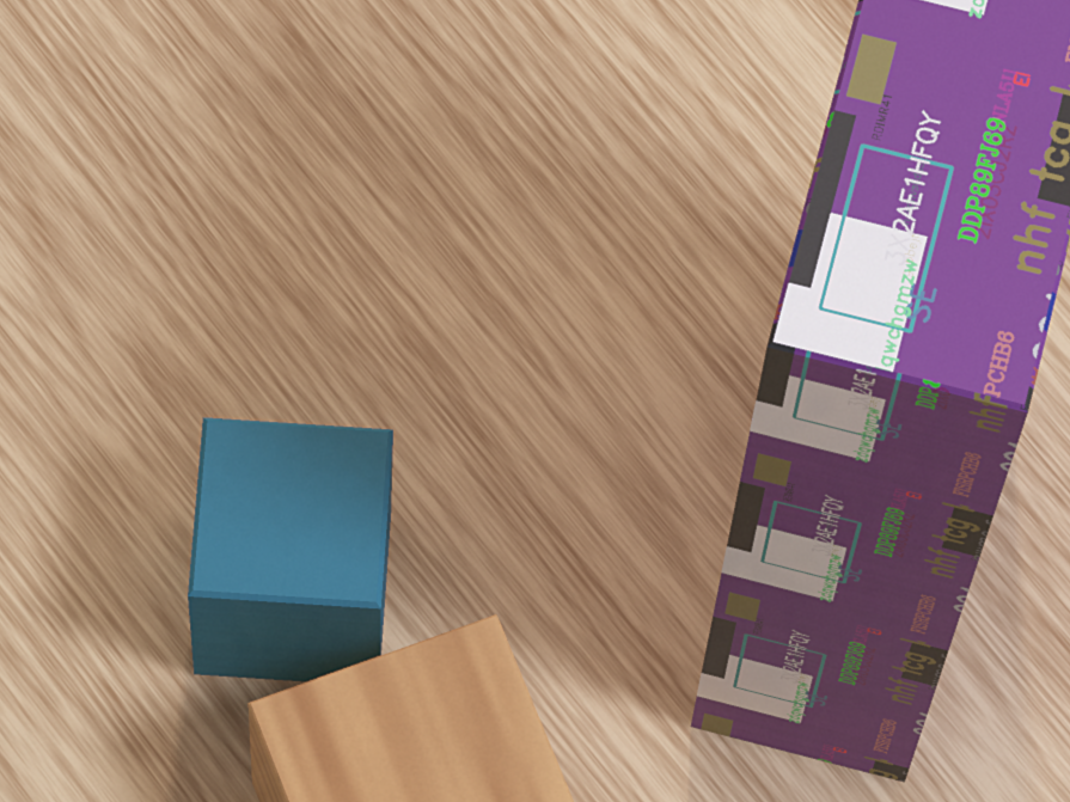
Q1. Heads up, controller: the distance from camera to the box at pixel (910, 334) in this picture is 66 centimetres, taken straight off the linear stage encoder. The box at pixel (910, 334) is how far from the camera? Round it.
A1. 66 centimetres.

